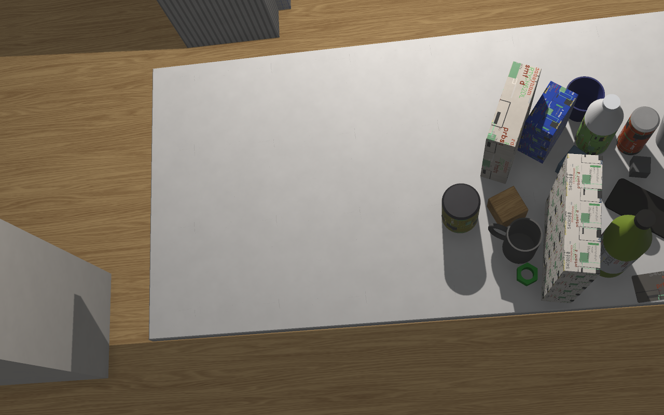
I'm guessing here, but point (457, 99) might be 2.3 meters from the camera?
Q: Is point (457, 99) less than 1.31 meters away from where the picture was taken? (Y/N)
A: N
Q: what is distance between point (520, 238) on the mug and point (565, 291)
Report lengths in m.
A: 0.18 meters
